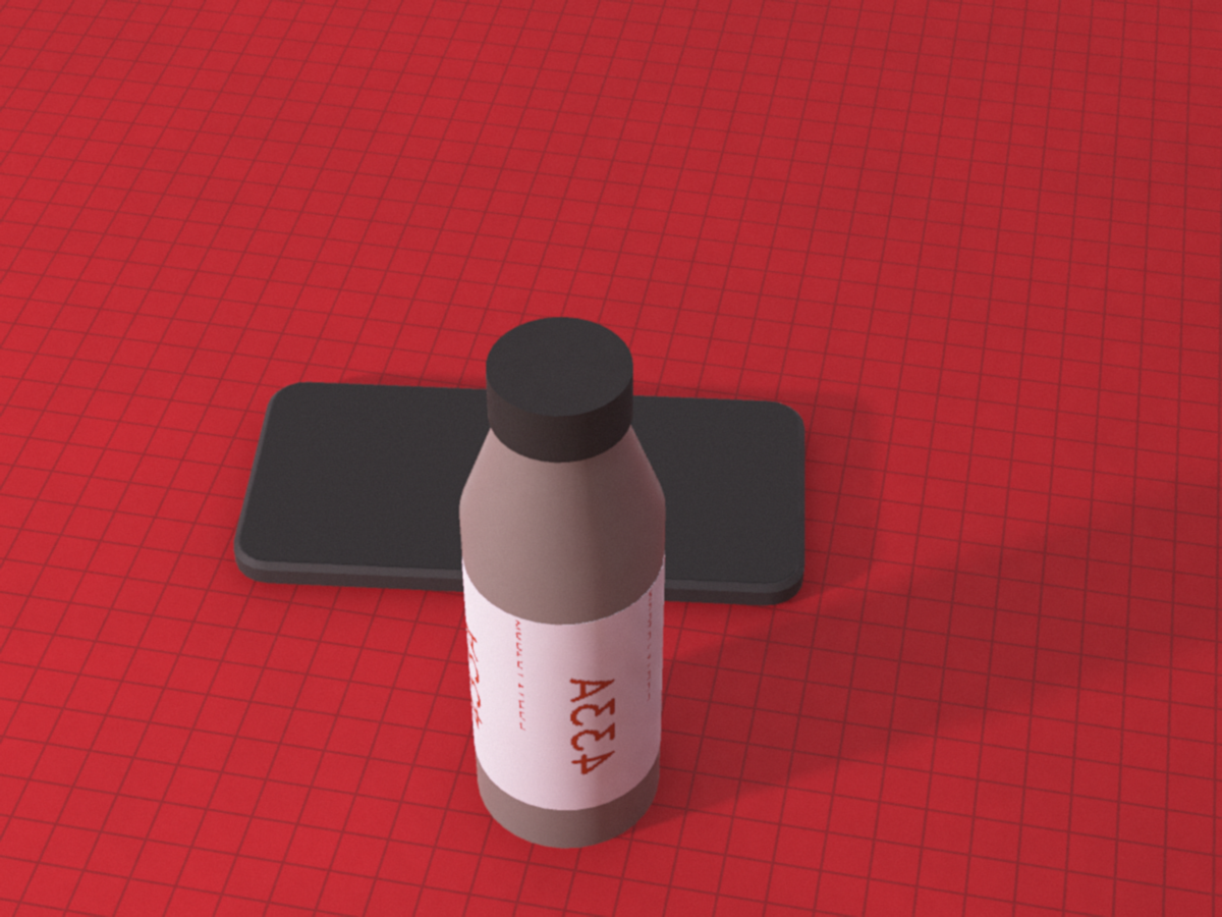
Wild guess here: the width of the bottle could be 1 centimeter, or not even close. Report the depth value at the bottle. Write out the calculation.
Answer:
Physical size ≈ 4.3 cm
Edges: (464, 582), (663, 582)
Size in pixels = 663 - 464 = 199 px
Focal length ≈ 2260 px
Distance from the camera = focal length × physical size / size in pixels = 2260 × 4.3 / 199 = 48.8 cm
